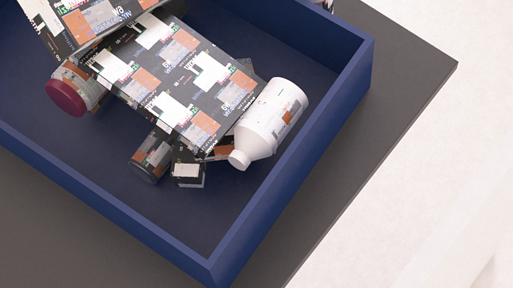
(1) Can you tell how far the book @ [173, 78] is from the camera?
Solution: 1.38 metres
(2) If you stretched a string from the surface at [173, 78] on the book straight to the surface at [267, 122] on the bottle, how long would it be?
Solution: 0.14 metres
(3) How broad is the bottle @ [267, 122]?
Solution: 0.06 metres
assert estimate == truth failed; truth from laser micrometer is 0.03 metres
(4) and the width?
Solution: 0.03 metres
